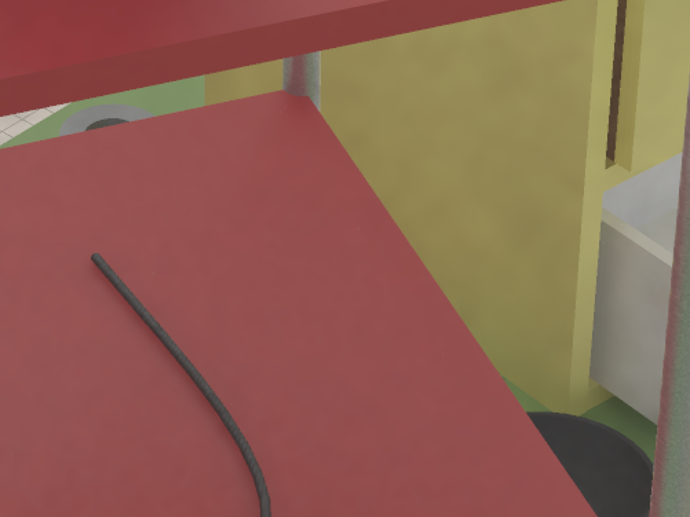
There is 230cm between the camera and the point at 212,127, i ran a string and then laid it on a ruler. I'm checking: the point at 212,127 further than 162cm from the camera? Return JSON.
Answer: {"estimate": true}
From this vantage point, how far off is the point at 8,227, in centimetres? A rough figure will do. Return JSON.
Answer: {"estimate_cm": 222}
